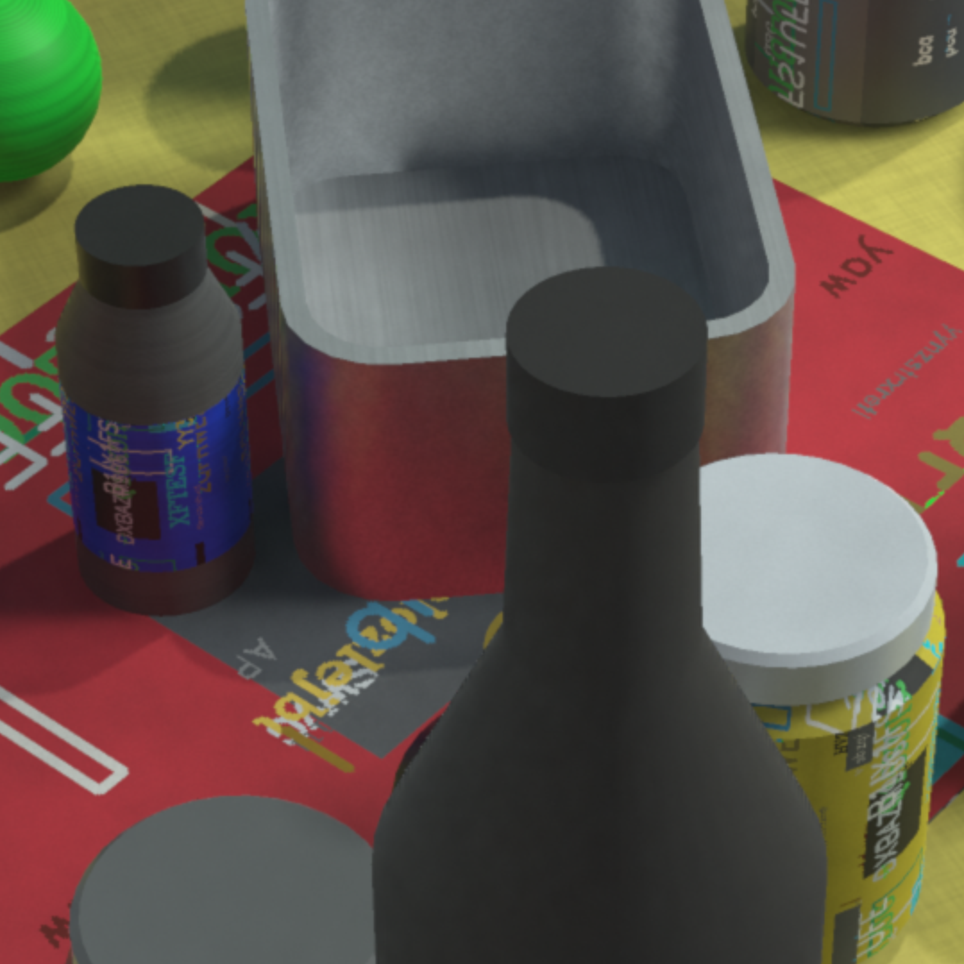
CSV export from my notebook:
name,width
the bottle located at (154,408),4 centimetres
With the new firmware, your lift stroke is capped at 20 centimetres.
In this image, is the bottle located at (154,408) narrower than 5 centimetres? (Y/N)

Y

